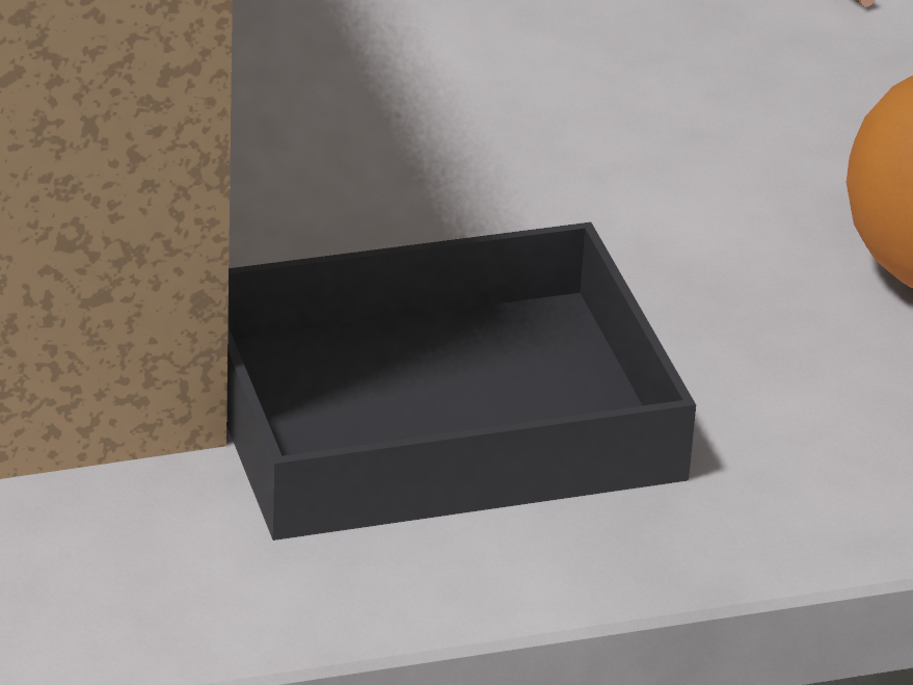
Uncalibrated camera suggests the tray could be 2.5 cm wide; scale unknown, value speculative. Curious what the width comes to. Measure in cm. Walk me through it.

Distance ≈ 97.6 cm
Opposite edges: (226, 407), (662, 345)
Span in pixels = sqrt((662 - 226)^2 + (407 - 345)^2) = 440 px
Focal length ≈ 3760 px
Physical span = distance * span in pixels / focal length = 97.6 * 440 / 3760 = 11.4 cm
